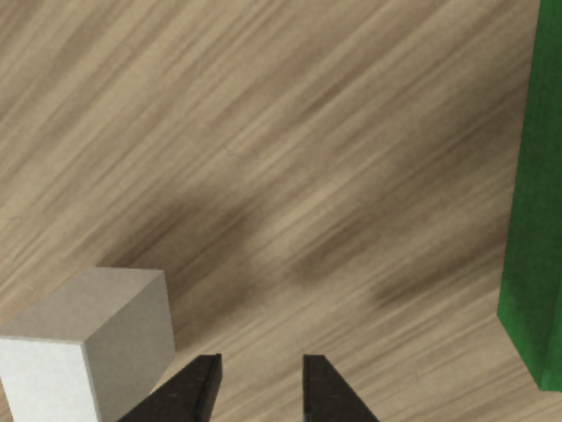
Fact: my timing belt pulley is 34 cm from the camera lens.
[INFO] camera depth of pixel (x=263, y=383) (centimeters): 15.9
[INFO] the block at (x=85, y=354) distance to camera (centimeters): 11
